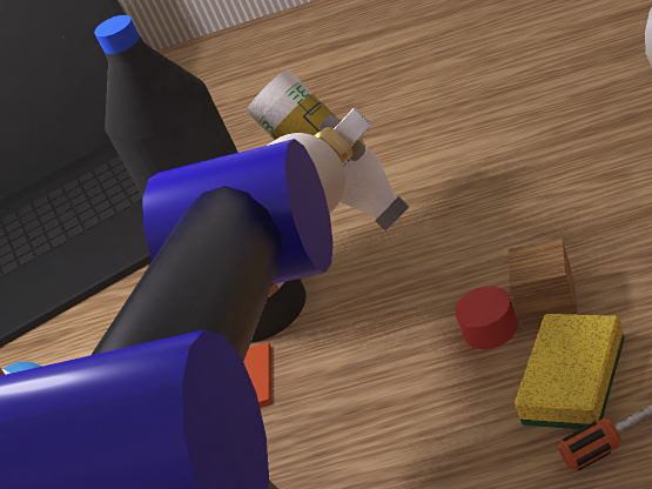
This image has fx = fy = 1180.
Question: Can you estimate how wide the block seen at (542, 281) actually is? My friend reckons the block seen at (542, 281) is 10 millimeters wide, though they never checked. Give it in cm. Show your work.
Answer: Depth ~ 94.6 cm
Edge pixels: (510, 288), (572, 275)
Span in pixels = sqrt((572 - 510)**2 + (288 - 275)**2) = 63 px
Actual span = depth * span in pixels / focal length = 94.6 * 63 / 1180 = 5.1 cm
